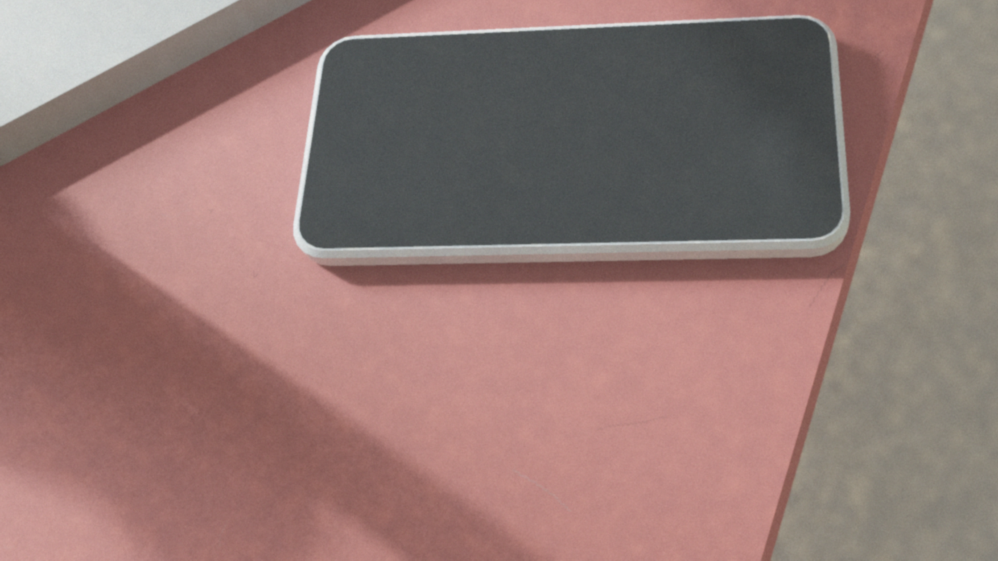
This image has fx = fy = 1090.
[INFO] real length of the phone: 14.2 cm
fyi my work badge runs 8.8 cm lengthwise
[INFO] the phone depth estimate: 28.3 cm
